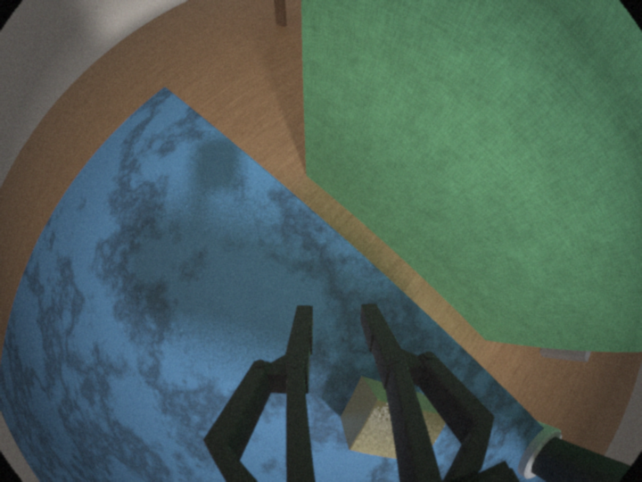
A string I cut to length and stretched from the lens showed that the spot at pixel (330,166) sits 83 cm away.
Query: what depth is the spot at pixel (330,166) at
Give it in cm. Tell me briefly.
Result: Depth: 83 cm.
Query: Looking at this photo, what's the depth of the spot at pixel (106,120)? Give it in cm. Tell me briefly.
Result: 117.1 cm from the camera.
